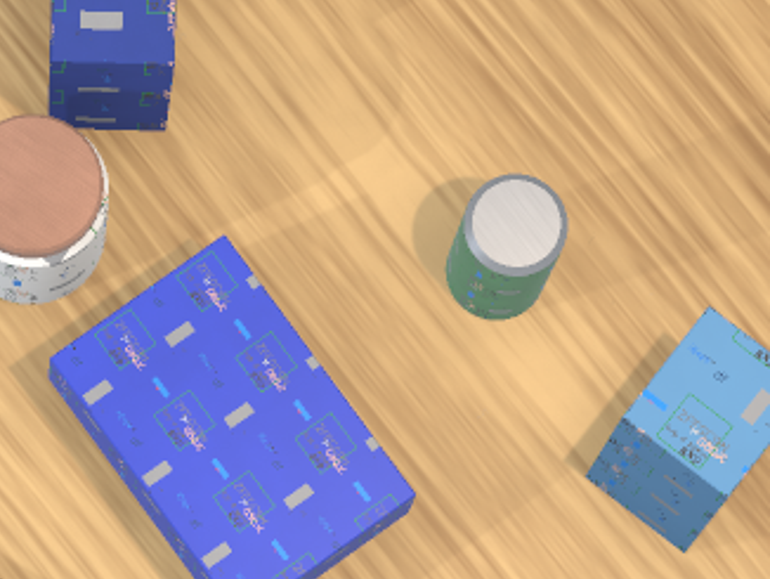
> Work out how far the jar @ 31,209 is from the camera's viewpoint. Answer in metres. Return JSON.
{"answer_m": 3.14}
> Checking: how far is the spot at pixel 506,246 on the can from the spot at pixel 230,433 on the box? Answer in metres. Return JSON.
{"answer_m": 0.18}
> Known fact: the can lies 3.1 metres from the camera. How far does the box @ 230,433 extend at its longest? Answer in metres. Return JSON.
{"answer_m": 0.17}
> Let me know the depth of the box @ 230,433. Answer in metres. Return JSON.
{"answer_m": 3.15}
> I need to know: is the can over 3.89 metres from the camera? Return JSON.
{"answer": false}
